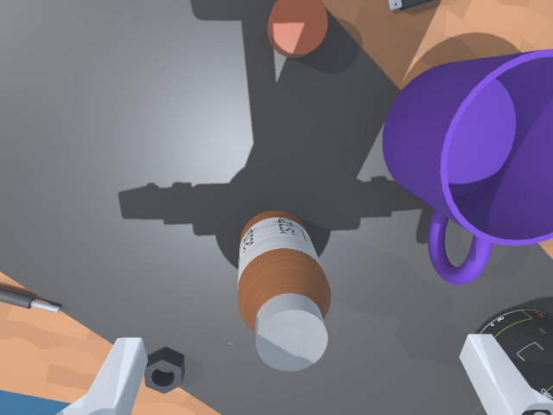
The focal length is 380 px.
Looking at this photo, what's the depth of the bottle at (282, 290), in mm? 166 millimetres.
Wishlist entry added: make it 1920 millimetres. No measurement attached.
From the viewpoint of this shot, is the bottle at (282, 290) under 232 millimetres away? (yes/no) Yes.
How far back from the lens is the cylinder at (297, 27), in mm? 196 millimetres.
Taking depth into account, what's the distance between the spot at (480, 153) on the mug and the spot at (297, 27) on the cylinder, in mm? 143 millimetres.
